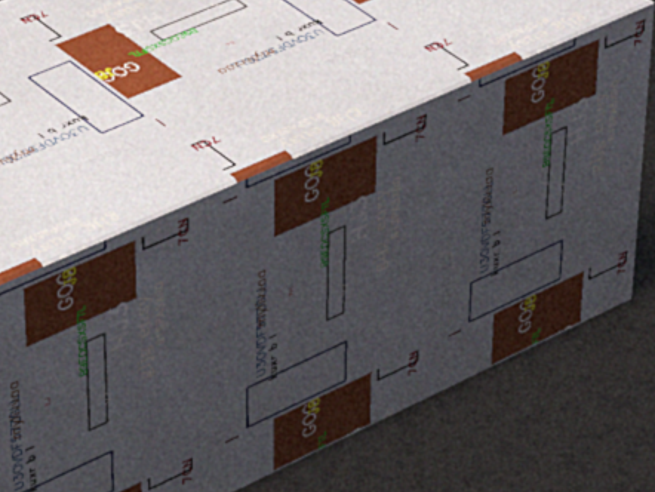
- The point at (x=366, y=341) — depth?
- approximately 88 cm
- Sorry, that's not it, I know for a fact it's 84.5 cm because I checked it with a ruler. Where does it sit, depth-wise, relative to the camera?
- 84.5 cm
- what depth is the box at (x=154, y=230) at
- approximately 77.9 cm
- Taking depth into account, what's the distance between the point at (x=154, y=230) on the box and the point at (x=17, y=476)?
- approximately 6.5 cm
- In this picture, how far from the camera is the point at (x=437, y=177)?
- approximately 83.3 cm
